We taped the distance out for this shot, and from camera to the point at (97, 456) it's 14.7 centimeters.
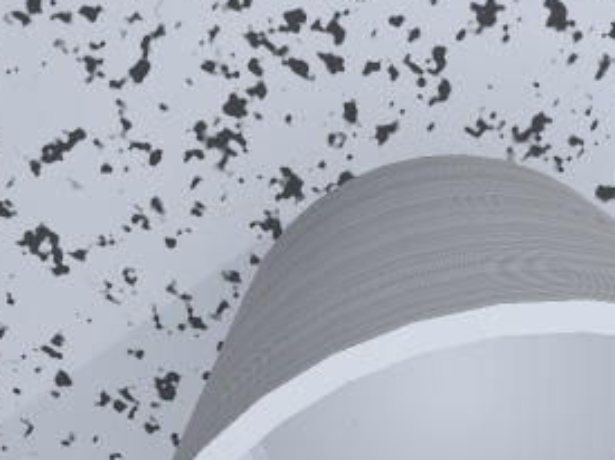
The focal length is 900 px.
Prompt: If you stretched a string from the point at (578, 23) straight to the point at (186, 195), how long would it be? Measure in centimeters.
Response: about 6.2 centimeters

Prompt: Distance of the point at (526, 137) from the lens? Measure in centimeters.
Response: about 13.2 centimeters

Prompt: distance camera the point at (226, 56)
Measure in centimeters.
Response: about 13.3 centimeters

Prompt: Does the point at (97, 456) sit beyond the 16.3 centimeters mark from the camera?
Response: no

